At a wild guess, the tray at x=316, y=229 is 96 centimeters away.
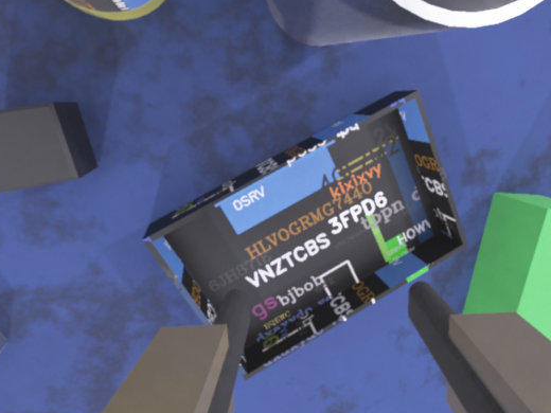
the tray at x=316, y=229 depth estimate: 21 centimeters
